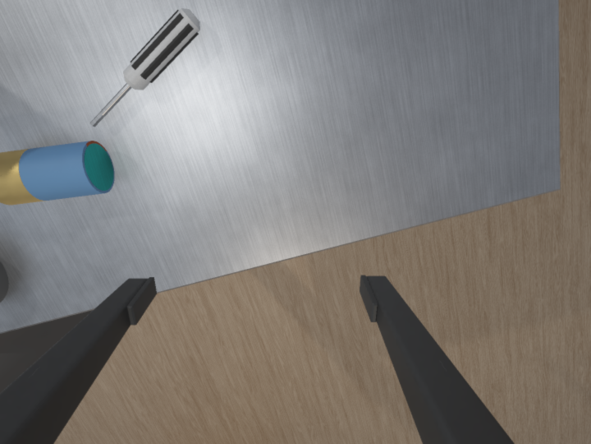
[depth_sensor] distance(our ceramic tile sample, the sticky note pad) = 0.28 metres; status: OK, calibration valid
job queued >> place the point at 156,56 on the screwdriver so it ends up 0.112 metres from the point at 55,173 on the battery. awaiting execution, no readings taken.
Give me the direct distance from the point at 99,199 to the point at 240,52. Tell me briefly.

My estimate is 0.139 metres.

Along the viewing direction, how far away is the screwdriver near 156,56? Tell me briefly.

Close to 0.192 metres.

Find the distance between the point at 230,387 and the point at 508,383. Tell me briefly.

approx 1.106 metres

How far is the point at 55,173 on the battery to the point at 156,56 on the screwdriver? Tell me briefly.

roughly 0.09 metres

